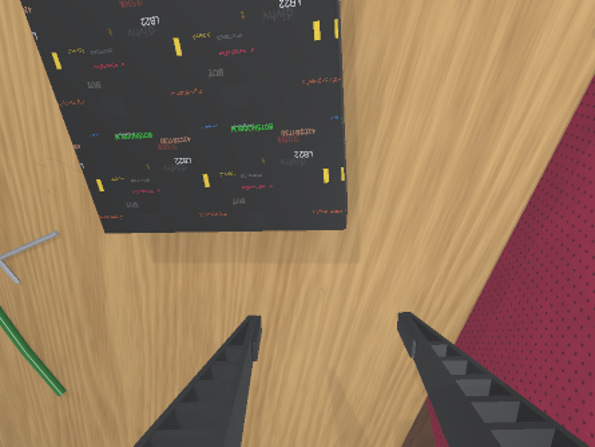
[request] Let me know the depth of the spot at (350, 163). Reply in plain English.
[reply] The spot at (350, 163) has a depth from the camera of 164 millimeters.
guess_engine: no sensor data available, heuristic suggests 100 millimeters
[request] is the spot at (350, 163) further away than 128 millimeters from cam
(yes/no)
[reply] Yes.
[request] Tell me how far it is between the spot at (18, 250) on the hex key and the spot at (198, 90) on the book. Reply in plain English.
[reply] Measured point to point, the spot at (18, 250) on the hex key and the spot at (198, 90) on the book are 173 millimeters apart.
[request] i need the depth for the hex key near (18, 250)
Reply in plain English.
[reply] The distance from the camera to the hex key near (18, 250) is 218 millimeters.
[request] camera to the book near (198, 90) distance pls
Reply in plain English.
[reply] Measured from the camera, the book near (198, 90) is 135 millimeters away.
